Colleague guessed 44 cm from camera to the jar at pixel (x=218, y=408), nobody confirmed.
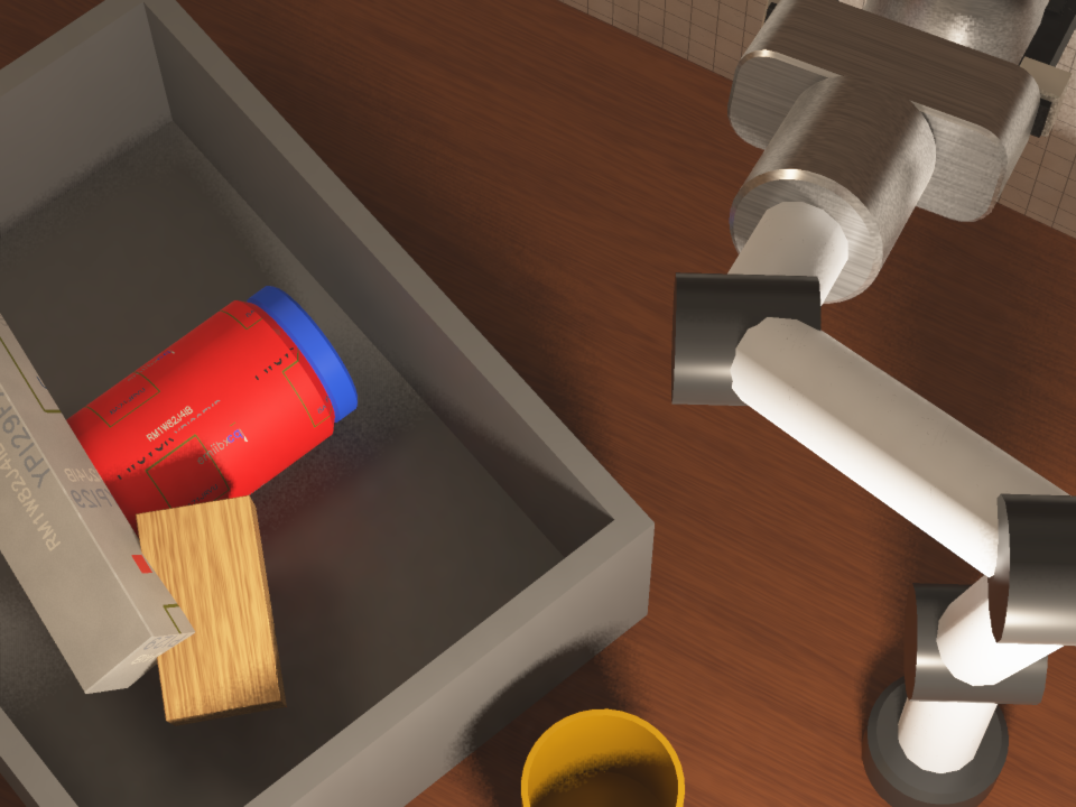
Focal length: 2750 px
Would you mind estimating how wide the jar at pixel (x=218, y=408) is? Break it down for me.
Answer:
Distance from the camera ≈ 137.1 cm
Endpoints: (168, 347), (264, 483)
Size in the image = sqrt((264 - 168)^2 + (483 - 347)^2) = 166 px
Physical size = distance from the camera * size in the image / focal length = 137.1 * 166 / 2750 = 8.3 cm
